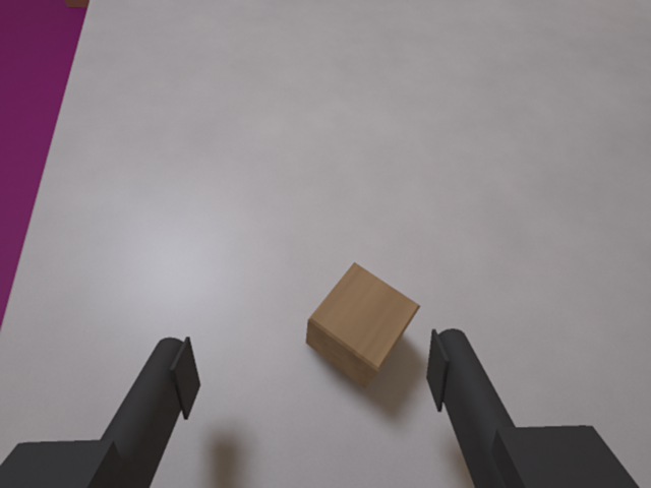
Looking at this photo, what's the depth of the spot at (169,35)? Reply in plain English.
Around 27.9 cm.

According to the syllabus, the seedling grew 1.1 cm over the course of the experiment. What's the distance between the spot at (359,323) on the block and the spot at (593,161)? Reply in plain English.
Around 20.9 cm.

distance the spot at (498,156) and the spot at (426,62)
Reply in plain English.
Just about 10.2 cm.

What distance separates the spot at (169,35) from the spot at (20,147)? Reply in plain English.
Somewhere around 156.4 cm.

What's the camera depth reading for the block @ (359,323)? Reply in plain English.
13.8 cm from the camera.

